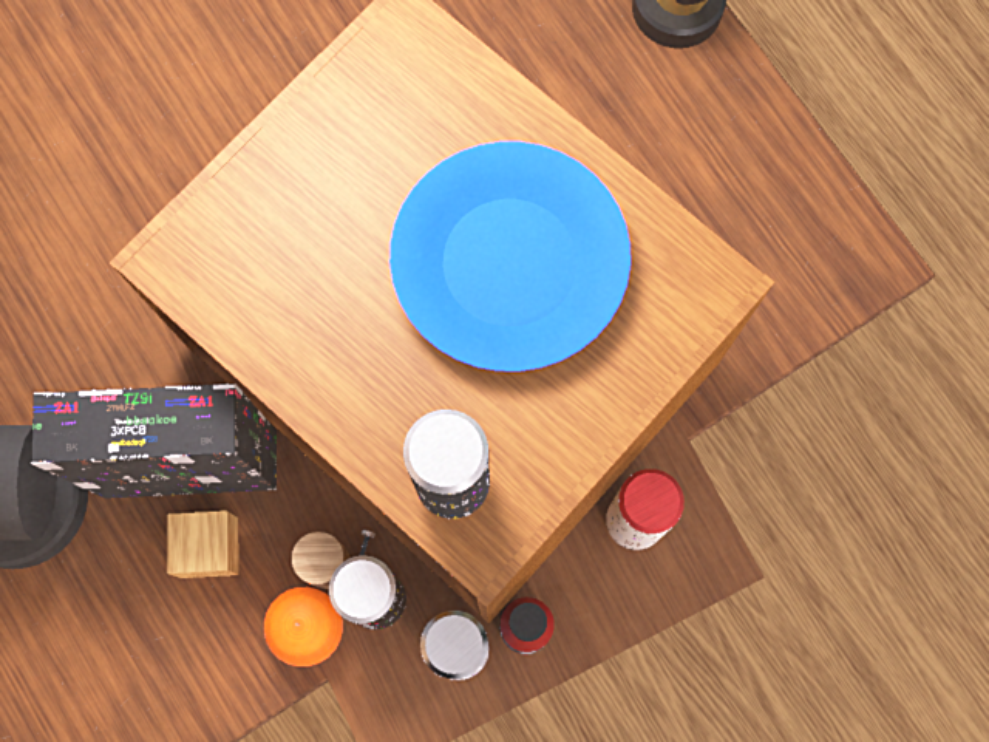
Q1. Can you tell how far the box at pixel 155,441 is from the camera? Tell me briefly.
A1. In camera coordinates, the box at pixel 155,441 has a depth of 101.7 centimetres.

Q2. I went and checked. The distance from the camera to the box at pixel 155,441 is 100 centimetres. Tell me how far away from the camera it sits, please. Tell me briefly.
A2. Seen from the camera, the box at pixel 155,441 lies at a depth of 100 centimetres.

